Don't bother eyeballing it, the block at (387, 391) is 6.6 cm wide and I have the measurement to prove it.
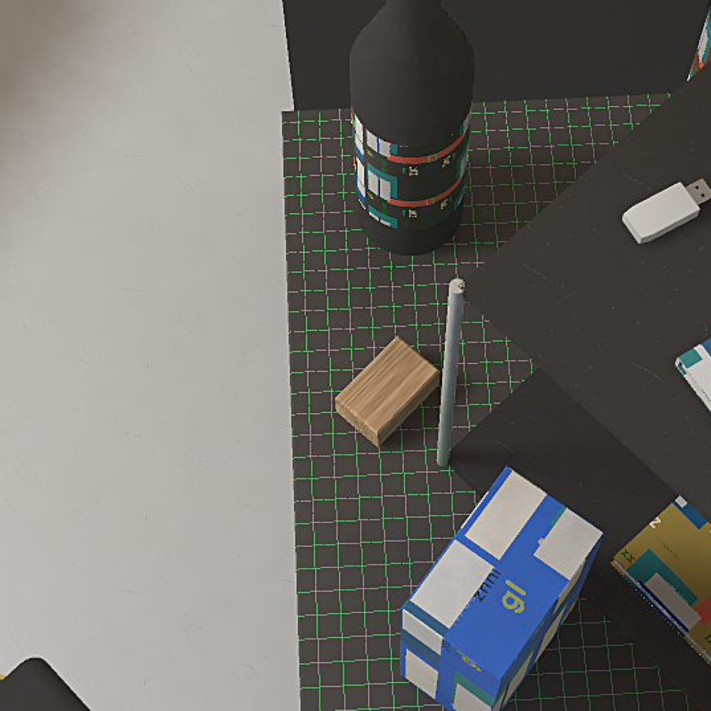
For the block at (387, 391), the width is 6.6 cm.
